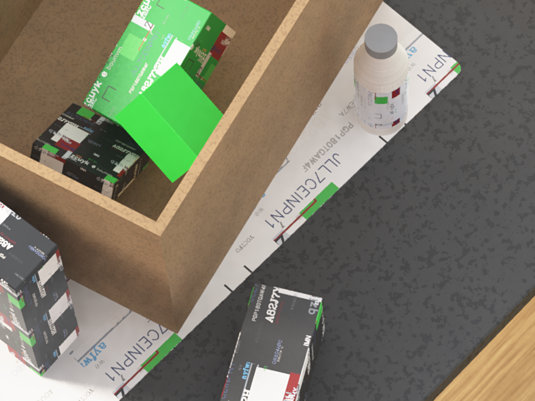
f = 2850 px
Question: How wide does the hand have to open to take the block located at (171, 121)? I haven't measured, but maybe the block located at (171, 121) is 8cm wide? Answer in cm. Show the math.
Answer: Depth: about 255.6 cm
Edges: (143, 150), (205, 95)
Span in the image = sqrt((205 - 143)^2 + (150 - 95)^2) = 83 px
Real span = depth * span in the image / focal length = 255.6 * 83 / 2850 = 7.4 cm
